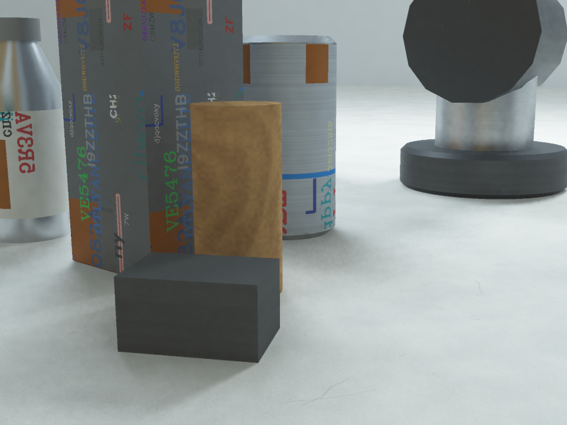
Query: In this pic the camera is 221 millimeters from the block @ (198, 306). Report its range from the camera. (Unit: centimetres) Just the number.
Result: 22.1
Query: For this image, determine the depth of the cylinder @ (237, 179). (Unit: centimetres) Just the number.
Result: 26.6
